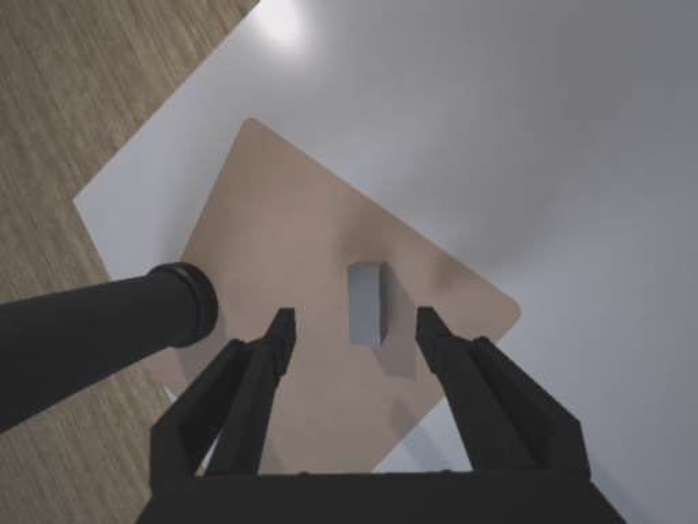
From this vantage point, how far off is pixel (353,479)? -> Somewhere near 61 mm.
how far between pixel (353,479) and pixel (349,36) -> About 271 mm, straight-line.
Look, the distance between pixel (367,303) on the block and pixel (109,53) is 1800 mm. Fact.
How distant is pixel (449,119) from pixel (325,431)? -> It comes to 297 mm.
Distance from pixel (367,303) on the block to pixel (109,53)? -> That's given as 1800 mm.
